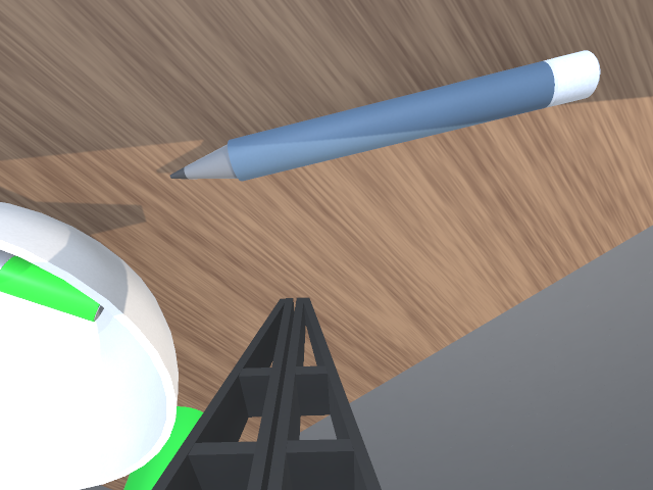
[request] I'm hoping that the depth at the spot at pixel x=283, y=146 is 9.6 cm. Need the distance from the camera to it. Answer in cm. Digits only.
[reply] 11.8
